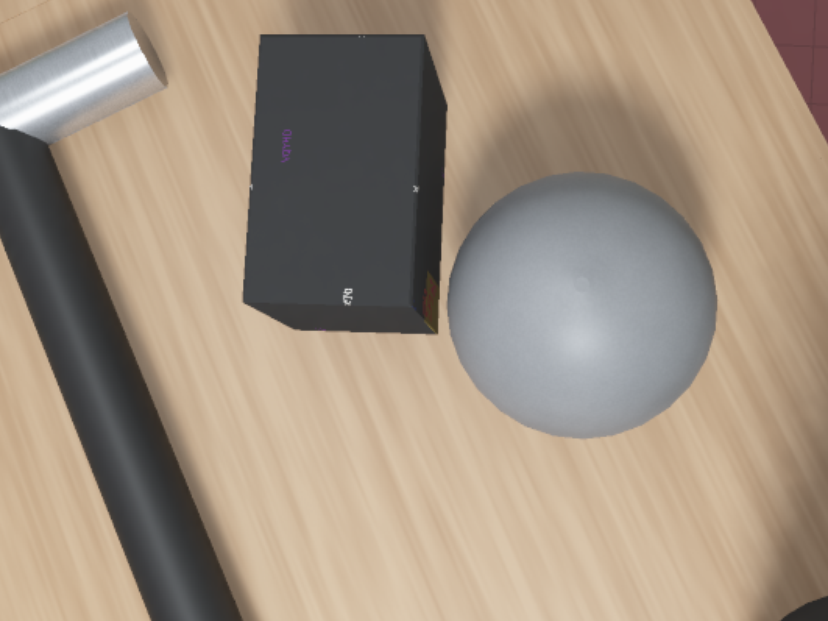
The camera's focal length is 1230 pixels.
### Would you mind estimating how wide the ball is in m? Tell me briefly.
Maybe 0.071 meters.

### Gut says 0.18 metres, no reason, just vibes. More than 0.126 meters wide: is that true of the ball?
No.

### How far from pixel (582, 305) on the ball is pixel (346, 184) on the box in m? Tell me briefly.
It comes to 0.071 meters.

